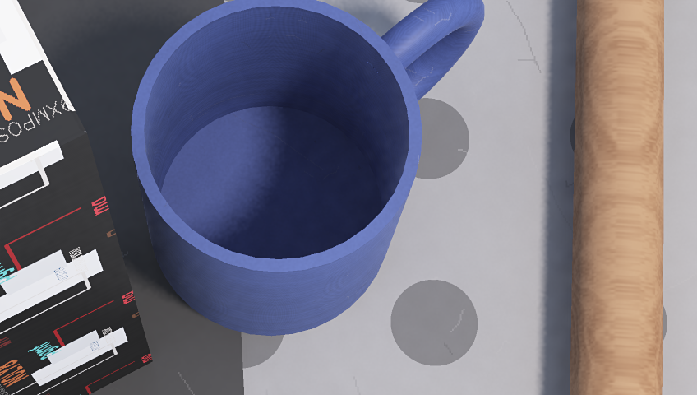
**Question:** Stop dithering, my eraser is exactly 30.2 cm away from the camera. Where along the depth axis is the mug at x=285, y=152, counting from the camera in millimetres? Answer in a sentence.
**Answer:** Seen from the camera, the mug at x=285, y=152 lies at a depth of 455mm.

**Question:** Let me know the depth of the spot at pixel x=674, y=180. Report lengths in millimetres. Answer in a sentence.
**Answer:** Relative to the camera, the spot at pixel x=674, y=180 sits at a depth of 466mm.

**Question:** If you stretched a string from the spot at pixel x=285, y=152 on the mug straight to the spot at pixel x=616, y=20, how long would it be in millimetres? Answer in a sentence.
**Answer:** The spot at pixel x=285, y=152 on the mug and the spot at pixel x=616, y=20 are 99mm apart.

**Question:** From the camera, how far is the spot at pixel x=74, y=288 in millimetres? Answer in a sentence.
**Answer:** The spot at pixel x=74, y=288 has a depth from the camera of 326mm.

